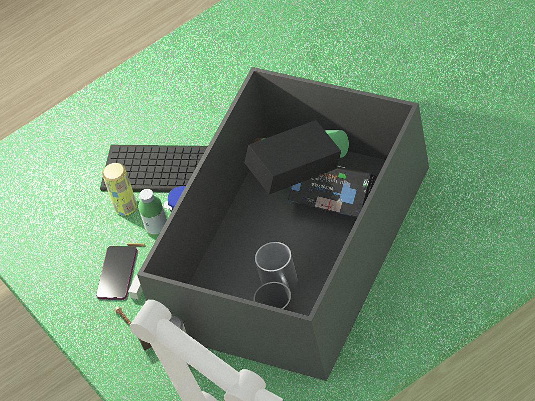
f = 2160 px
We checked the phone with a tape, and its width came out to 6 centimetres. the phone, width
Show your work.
Actual span ≈ 6.0 cm, as given
So the width is 6.0 cm.
